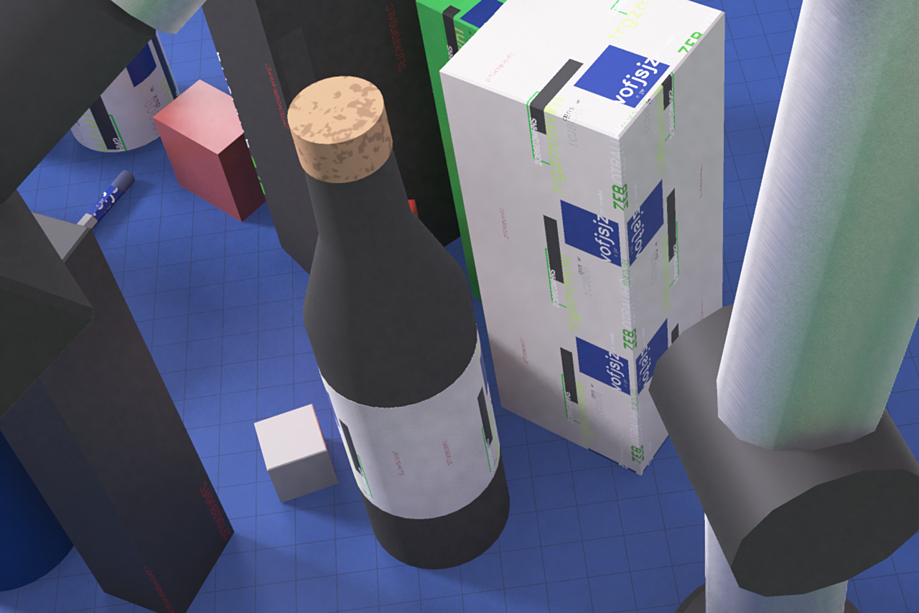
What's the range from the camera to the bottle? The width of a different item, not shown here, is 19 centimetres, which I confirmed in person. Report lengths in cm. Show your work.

Real span: about 5.8 cm
Edges: (312, 348), (470, 296)
Span in the image = sqrt((470 - 312)^2 + (348 - 296)^2) = 166 px
Focal length: about 1490 px
Distance = focal length * real span / span in the image = 1490 * 5.8 / 166 = 52.1 cm
